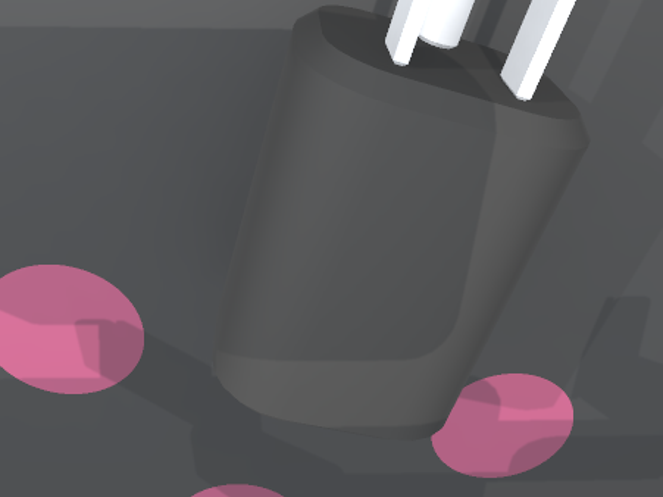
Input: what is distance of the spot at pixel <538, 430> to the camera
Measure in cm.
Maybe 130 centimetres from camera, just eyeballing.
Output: 12.8 centimetres
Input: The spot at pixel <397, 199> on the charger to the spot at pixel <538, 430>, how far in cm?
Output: 7.2 centimetres
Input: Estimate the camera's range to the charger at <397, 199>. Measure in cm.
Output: 7.3 centimetres
